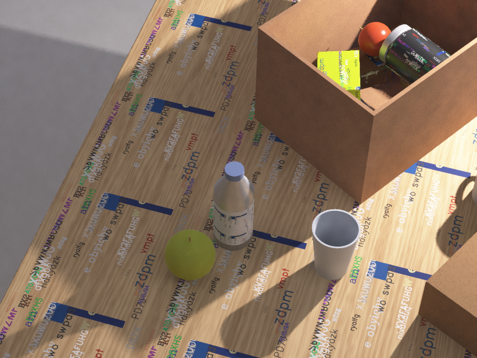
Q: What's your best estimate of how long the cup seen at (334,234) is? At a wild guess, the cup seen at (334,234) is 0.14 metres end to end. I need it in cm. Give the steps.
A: Distance from the camera ≈ 191.3 cm
Opposite edges: (336, 209), (336, 279)
Size in pixels = 279 − 209 = 70 px
Focal length ≈ 1220 px
Actual size = distance from the camera × size in pixels ÷ focal length = 191.3 × 70 ÷ 1220 = 11.0 cm
